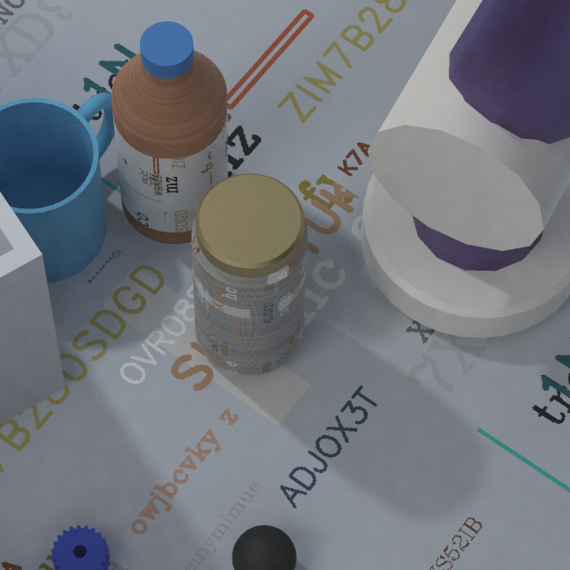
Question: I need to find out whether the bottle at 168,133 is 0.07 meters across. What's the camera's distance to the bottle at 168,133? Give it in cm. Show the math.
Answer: True size ≈ 6.6 cm
Opposite edges: (115, 133), (227, 131)
Apparent size = √((227 - 115)² + (133 - 131)²) = 112 px
Focal length ≈ 2150 px
Depth = focal length · true size / apparent size = 2150 · 6.6 / 112 = 126.7 cm
